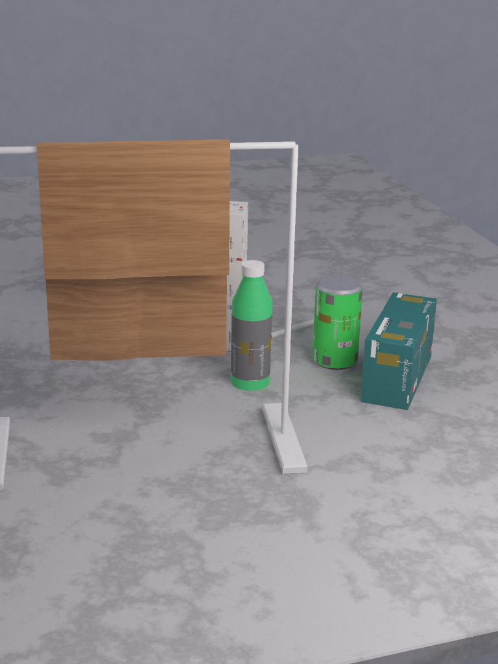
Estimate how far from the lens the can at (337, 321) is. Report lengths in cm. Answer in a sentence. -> The range from the camera to the can at (337, 321) is 155 centimetres.
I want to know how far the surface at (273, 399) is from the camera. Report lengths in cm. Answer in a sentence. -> The distance between the lens and the surface at (273, 399) is 150 centimetres.
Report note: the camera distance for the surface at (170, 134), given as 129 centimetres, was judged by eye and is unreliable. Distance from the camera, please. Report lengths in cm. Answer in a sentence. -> Along the camera's viewing axis, the surface at (170, 134) is 395 centimetres out.
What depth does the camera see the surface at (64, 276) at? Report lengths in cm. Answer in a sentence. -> The surface at (64, 276) sits 126 centimetres from the camera.
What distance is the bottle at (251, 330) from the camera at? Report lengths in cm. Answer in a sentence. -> In camera coordinates, the bottle at (251, 330) has a depth of 148 centimetres.
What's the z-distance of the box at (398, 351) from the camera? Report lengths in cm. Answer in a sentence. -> The z-distance from the camera to the box at (398, 351) is 145 centimetres.
